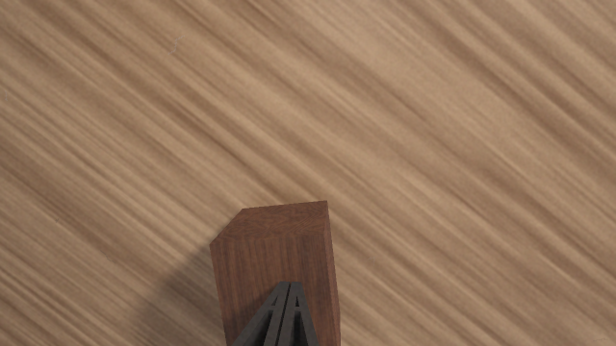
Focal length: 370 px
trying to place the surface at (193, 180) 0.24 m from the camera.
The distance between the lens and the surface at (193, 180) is 0.199 m.
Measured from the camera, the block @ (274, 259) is 0.146 m away.
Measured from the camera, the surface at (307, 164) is 0.192 m away.
